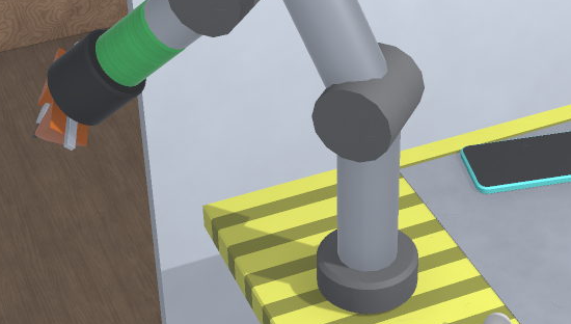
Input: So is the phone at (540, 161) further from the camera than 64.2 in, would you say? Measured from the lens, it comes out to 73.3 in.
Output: Yes
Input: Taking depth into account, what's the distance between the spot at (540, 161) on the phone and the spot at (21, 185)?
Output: 73.8 in
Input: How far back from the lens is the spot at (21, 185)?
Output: 136.3 in
